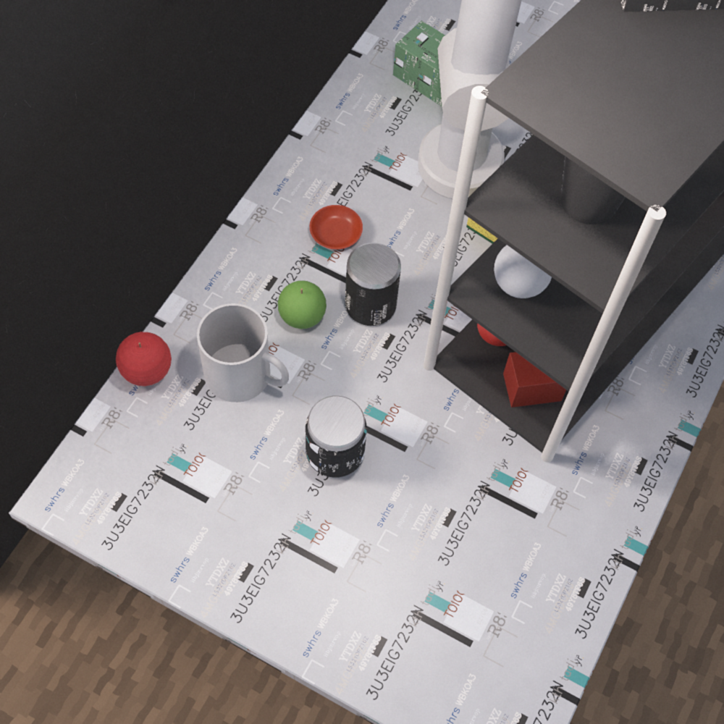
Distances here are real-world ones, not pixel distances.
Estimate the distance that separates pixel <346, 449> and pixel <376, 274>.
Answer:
0.25 m
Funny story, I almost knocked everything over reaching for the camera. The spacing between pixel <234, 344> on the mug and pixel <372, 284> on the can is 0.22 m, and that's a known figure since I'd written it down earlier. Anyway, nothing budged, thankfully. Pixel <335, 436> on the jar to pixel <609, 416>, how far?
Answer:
0.4 m
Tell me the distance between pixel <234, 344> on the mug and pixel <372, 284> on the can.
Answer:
0.22 m
